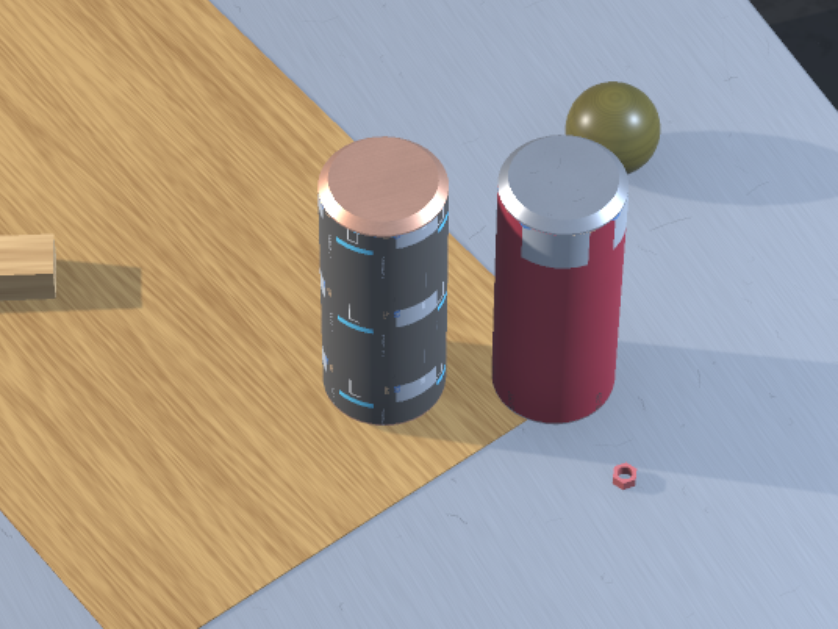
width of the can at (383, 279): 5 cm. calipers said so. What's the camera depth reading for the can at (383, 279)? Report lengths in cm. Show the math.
Physical size ≈ 5.0 cm (your figure)
Endpoints: (321, 280), (446, 280)
Size in the image = 446 - 321 = 125 px
Focal length ≈ 3640 px
Depth = focal length × physical size / size in the image = 3640 × 5.0 / 125 = 145.6 cm
